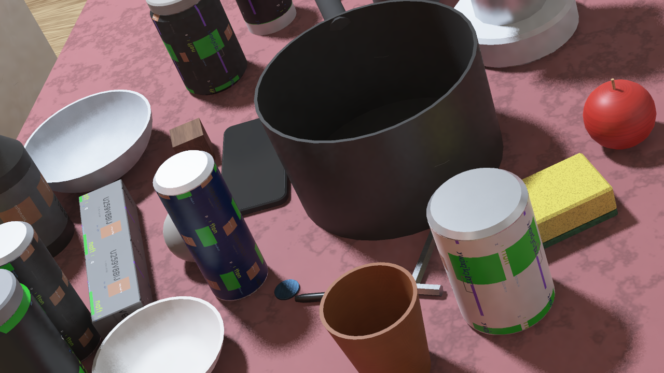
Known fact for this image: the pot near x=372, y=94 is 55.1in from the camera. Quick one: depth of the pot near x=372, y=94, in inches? 55.1in
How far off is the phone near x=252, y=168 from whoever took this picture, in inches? about 54.8in
